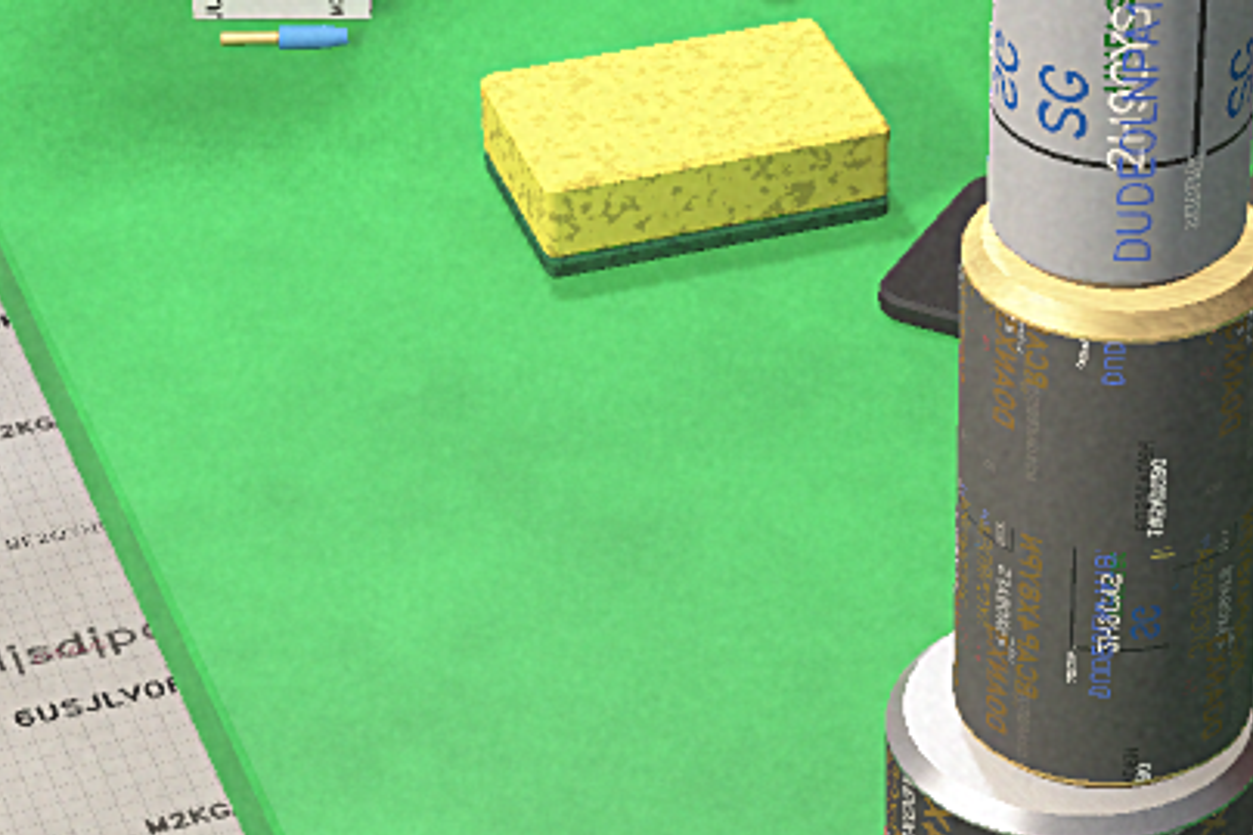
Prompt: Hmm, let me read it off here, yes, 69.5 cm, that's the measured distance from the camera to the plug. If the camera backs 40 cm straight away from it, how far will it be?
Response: 109.5 cm

